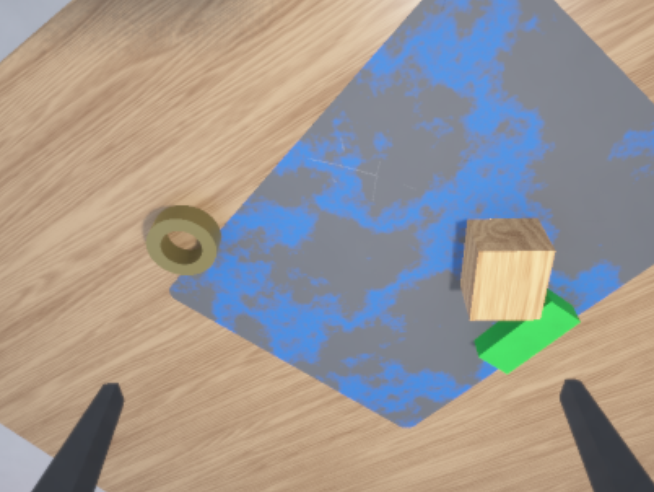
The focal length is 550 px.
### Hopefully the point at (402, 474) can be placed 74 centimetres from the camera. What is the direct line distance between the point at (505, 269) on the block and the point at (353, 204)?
12 centimetres

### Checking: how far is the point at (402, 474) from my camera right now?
62.6 centimetres

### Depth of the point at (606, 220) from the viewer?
41.8 centimetres

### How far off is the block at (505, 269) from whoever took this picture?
39.6 centimetres

